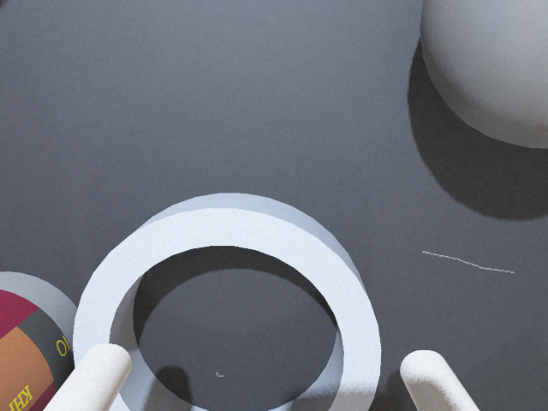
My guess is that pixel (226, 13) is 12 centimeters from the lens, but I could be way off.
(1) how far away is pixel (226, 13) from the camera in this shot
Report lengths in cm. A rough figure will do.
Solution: Roughly 15 centimeters.
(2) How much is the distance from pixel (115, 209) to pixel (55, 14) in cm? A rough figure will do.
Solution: Around 7 centimeters, point to point.
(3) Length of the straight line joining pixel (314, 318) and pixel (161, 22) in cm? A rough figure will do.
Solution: The distance is about 11 centimeters.
